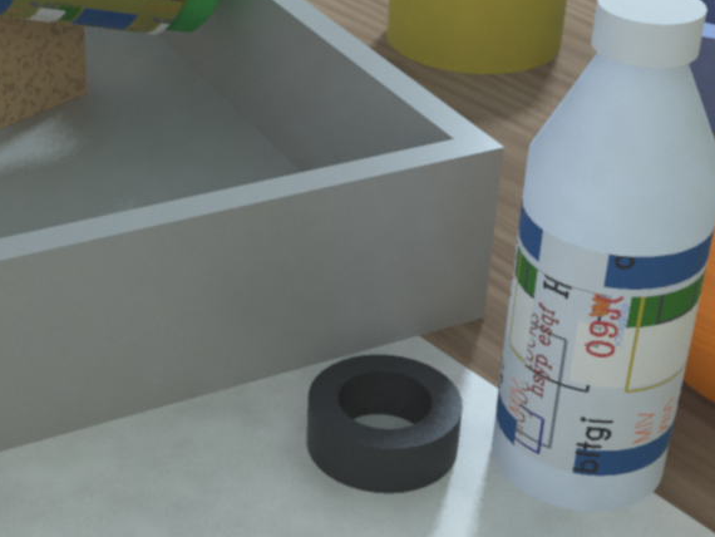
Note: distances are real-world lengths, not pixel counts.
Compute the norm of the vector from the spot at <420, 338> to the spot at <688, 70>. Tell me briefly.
Approximately 0.174 m.
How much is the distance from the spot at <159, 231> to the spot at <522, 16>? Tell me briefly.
It's about 0.343 m.
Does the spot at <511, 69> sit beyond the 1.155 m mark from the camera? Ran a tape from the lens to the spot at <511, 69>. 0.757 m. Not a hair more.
no
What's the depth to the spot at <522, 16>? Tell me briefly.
0.743 m from the camera.
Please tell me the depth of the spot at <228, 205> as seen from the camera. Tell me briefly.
0.47 m.
